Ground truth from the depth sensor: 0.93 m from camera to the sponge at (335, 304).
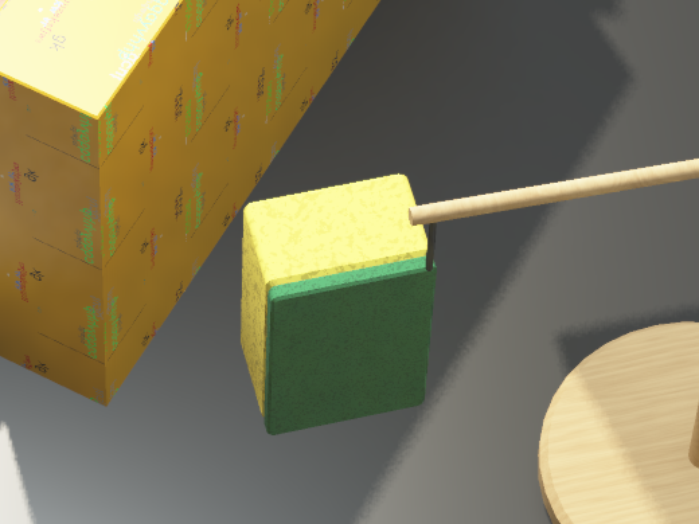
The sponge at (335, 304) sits 0.93 m from the camera.
